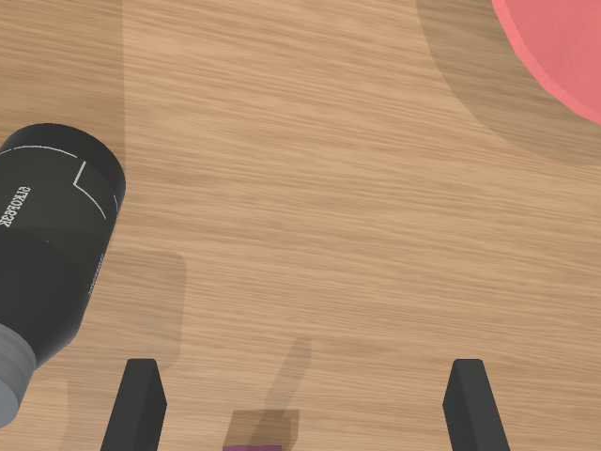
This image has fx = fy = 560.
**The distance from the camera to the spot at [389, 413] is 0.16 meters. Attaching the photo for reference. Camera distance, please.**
0.16 meters

